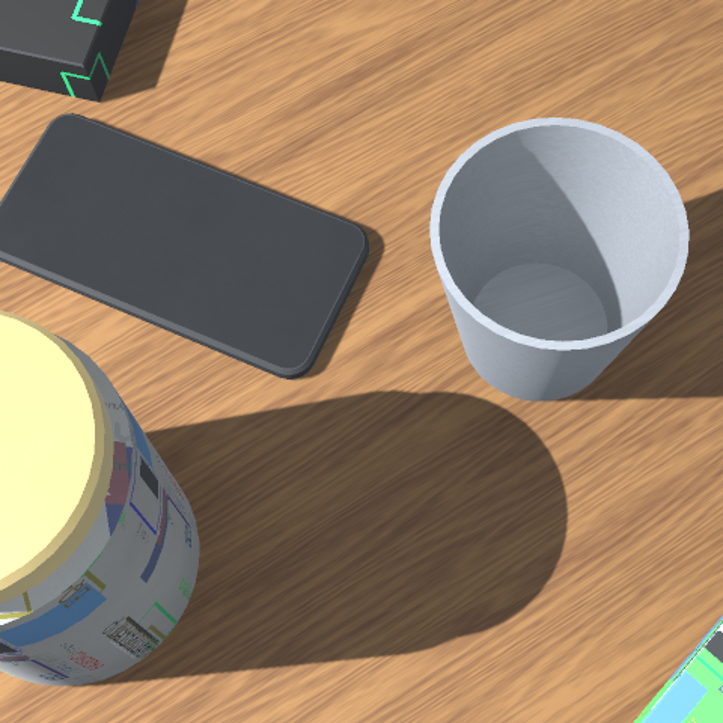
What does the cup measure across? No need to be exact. 9 cm
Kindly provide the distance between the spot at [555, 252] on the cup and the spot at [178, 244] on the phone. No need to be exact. 15 cm
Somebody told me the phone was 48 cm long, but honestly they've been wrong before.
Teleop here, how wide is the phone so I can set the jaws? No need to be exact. 7 cm
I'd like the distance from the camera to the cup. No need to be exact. 50 cm
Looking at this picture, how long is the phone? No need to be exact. 14 cm
